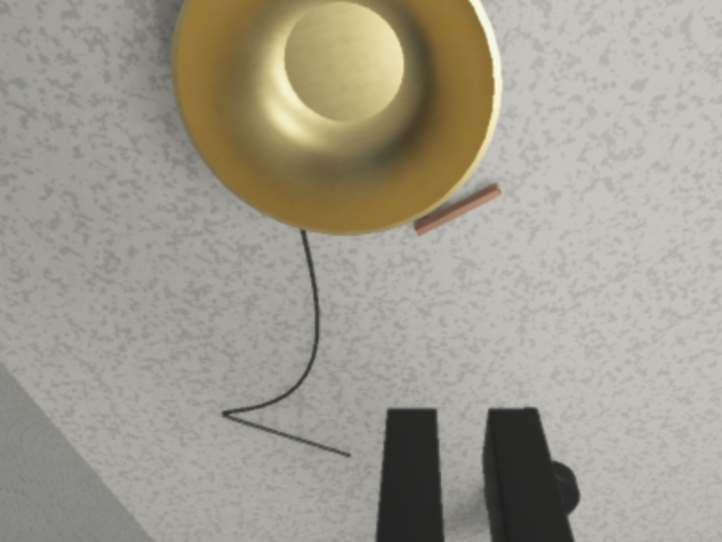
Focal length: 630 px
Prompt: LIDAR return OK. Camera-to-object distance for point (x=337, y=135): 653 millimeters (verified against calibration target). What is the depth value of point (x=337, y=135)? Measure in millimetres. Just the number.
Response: 653

